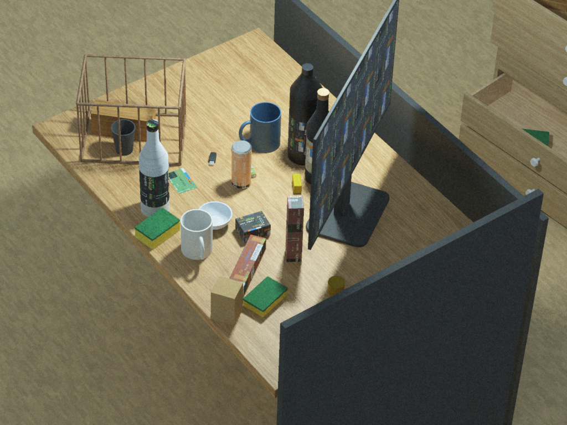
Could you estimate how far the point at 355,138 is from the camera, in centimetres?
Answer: ~462cm.
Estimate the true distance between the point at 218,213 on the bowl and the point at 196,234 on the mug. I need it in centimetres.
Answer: ~19cm.
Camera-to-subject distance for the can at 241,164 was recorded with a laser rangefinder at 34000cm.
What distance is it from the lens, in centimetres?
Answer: I think there's been a mix-up: it looks like 480cm, not 34000cm.
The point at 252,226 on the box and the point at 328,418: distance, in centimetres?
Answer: ~55cm.
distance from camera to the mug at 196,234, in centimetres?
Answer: ~461cm.
